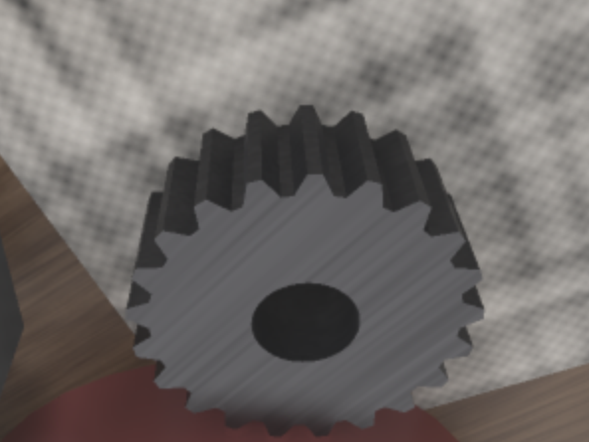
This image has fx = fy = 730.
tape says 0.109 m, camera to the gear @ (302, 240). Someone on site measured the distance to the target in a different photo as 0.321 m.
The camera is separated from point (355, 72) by 0.116 m.
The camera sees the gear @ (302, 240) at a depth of 0.109 m.
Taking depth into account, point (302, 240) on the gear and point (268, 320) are 0.025 m apart.
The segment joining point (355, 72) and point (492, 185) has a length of 0.034 m.
